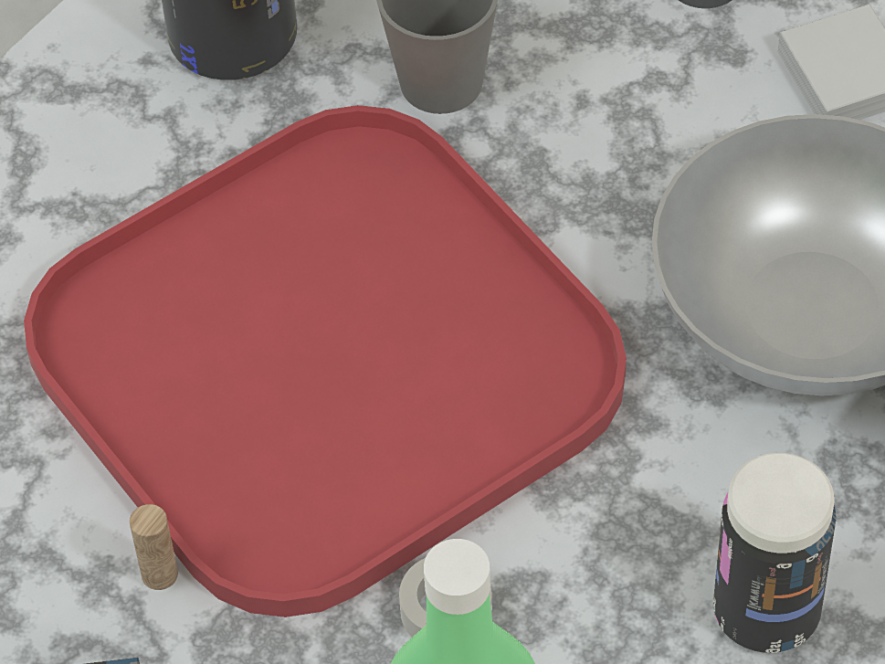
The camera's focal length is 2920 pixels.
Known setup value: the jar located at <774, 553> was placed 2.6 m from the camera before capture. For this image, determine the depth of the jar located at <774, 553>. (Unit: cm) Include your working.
Depth = 260.0 cm (from the question)
So the depth is 260.0 cm.
